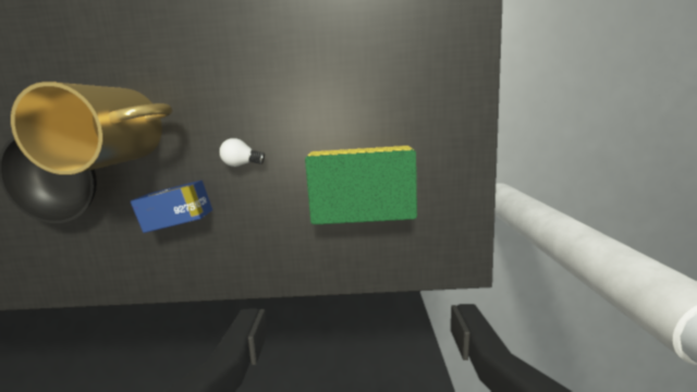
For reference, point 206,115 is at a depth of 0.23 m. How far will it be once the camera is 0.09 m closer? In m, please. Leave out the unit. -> 0.14
